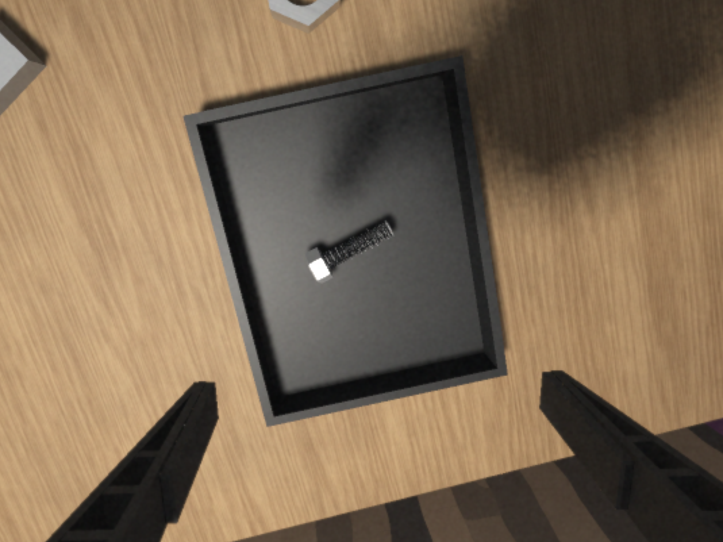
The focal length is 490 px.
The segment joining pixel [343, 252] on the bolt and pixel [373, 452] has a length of 125 mm.
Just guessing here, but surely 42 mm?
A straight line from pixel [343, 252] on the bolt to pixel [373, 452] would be 125 mm long.
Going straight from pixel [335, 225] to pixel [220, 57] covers 99 mm.
